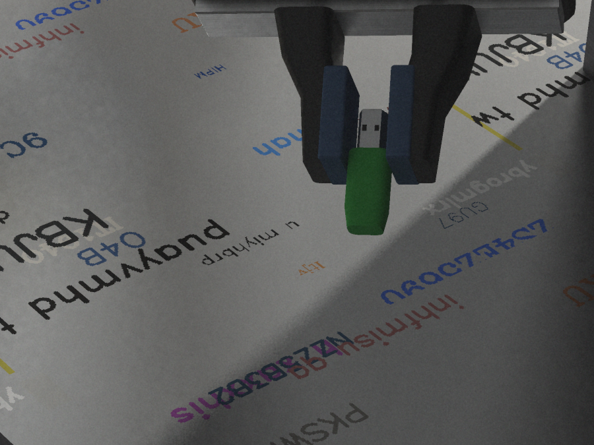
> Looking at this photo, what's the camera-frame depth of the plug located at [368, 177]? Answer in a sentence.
Measured from the camera, the plug located at [368, 177] is 24.6 in away.
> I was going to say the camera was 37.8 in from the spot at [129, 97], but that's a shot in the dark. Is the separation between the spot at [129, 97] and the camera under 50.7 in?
yes
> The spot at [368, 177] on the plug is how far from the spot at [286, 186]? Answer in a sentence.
The straight-line distance between the spot at [368, 177] on the plug and the spot at [286, 186] is 9.7 in.
